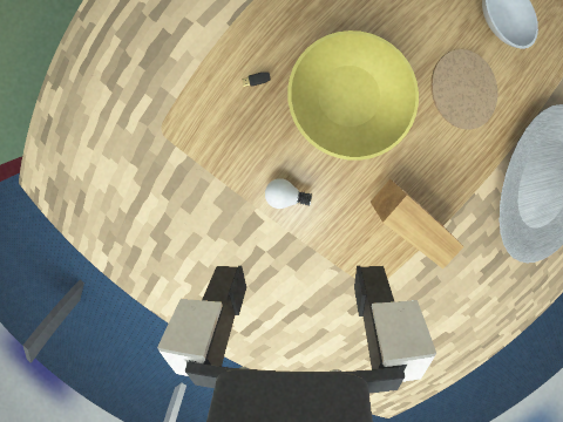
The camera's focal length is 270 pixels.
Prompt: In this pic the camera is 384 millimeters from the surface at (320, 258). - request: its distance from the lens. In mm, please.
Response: 384 millimeters

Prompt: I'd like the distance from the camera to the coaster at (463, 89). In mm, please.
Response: 263 millimeters

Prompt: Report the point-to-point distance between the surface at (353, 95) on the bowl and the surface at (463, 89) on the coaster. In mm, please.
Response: 154 millimeters

